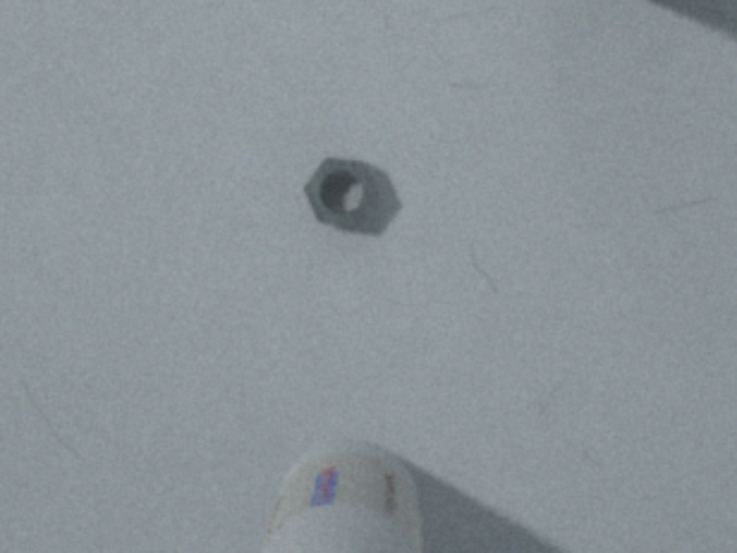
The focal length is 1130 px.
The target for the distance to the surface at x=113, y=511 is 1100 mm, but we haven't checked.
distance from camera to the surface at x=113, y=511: 357 mm
